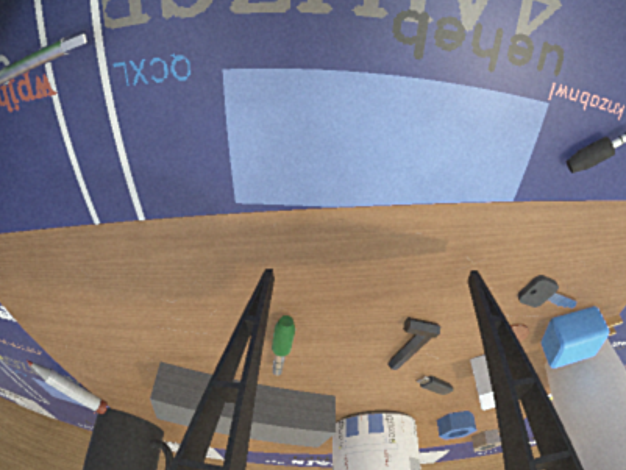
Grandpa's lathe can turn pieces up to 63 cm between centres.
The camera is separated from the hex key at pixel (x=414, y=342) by 18 cm.
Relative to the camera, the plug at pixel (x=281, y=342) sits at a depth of 17.3 cm.
